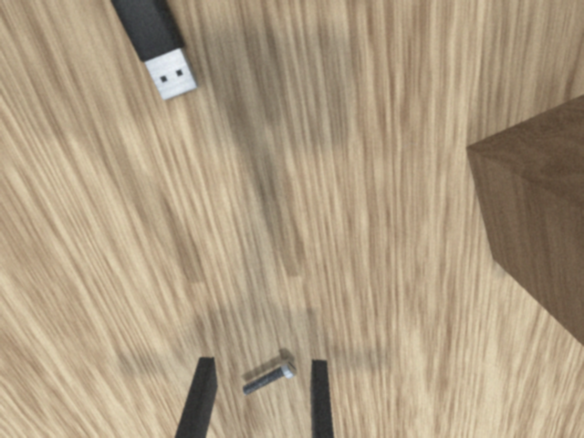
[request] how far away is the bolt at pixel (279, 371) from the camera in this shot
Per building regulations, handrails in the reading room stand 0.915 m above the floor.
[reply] approximately 0.171 m
